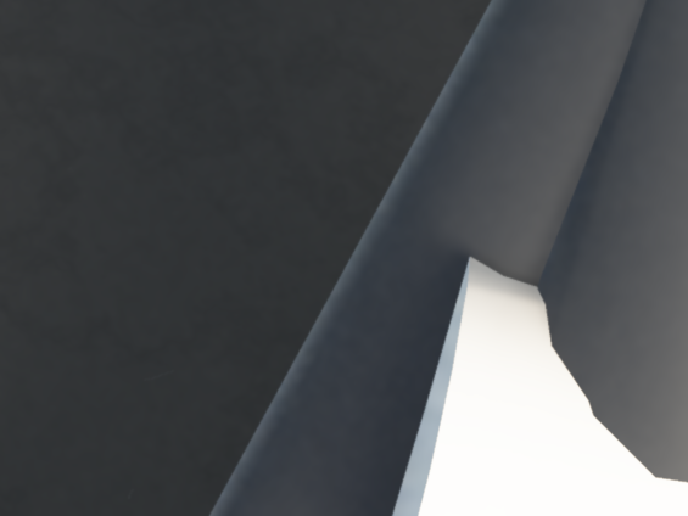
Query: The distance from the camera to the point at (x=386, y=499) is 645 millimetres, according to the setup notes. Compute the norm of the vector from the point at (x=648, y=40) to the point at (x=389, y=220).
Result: I get 76 millimetres.
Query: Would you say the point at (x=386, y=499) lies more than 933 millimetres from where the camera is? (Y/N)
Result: N
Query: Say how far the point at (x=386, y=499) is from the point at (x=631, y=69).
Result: I get 103 millimetres.
